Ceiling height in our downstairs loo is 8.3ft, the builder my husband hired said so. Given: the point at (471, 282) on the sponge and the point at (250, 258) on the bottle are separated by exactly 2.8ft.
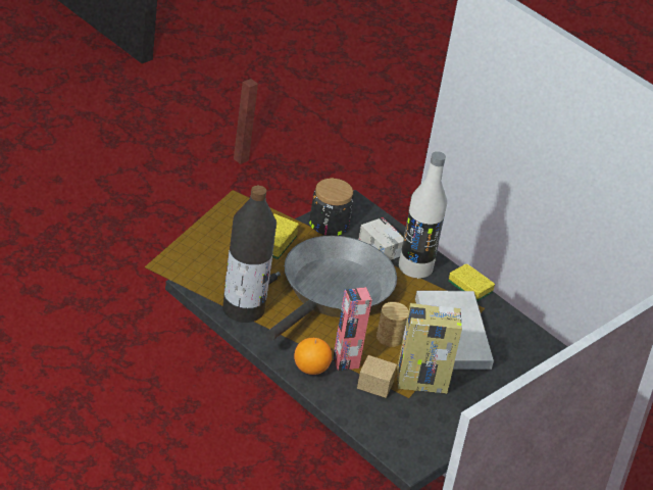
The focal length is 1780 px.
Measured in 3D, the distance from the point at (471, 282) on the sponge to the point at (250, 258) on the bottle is 2.8ft.
